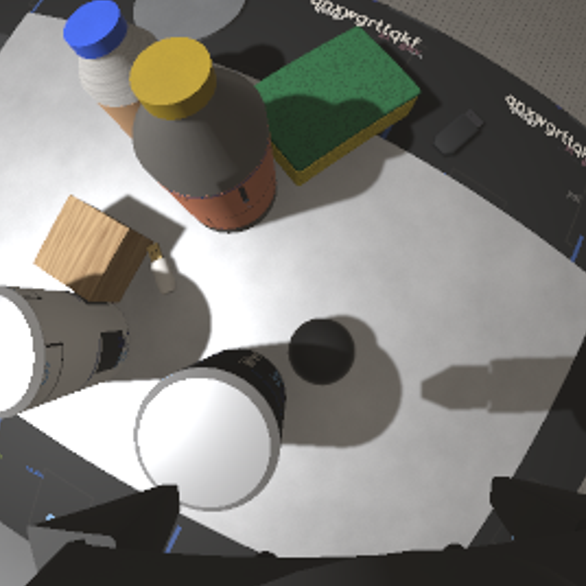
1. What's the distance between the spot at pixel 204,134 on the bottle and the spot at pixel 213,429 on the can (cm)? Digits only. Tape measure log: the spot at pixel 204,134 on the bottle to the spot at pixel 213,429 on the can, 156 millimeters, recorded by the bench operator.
15.6
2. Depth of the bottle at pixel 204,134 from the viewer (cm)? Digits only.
21.9
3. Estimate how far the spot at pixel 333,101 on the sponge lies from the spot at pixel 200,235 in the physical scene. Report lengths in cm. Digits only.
16.4
